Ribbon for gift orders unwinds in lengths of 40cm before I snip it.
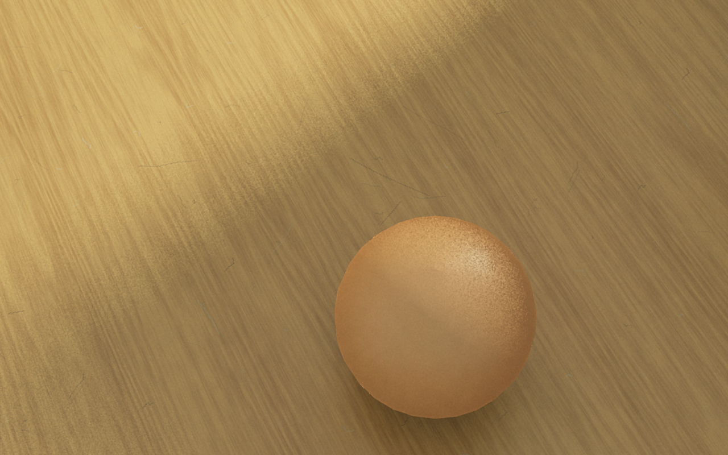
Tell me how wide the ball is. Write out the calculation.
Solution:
Depth ≈ 32.4 cm
Edge pixels: (364, 245), (506, 388)
Size in the image = √((506 - 364)² + (388 - 245)²) = 202 px
Focal length ≈ 1180 px
Actual size = depth × size in the image / focal length = 32.4 × 202 / 1180 = 5.5 cm
